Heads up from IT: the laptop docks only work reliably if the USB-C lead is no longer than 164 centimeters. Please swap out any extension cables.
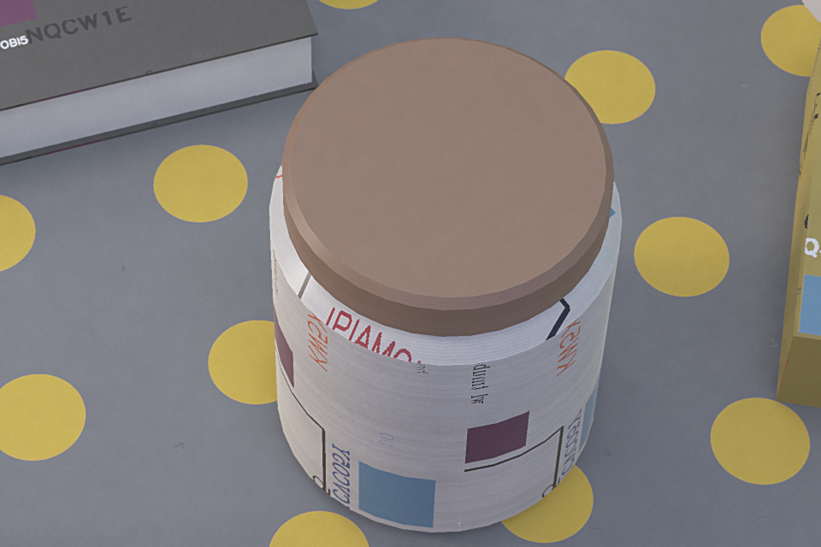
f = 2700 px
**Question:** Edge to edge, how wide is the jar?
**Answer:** 8 centimeters.

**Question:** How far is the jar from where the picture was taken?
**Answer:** 59 centimeters.

